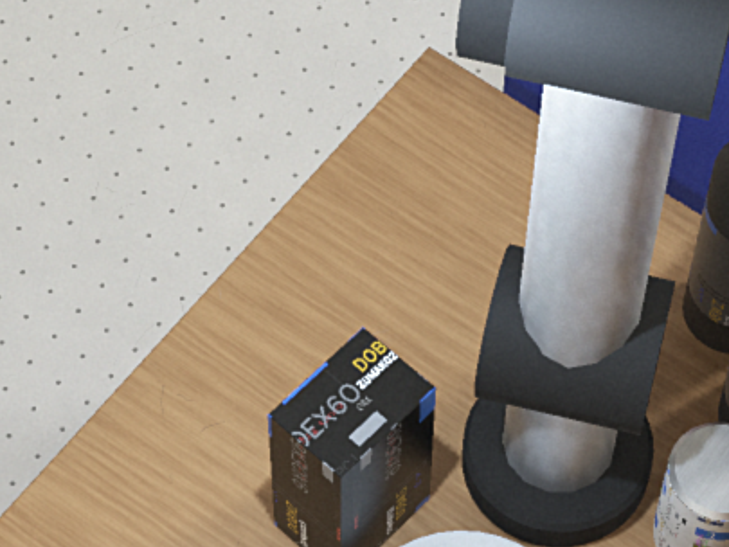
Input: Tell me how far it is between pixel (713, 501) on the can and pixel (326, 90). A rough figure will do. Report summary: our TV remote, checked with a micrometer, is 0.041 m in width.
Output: I get 1.2 m.
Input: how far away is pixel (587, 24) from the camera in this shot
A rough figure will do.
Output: Close to 1.3 m.
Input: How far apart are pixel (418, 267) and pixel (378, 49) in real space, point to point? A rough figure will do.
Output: My estimate is 1 m.
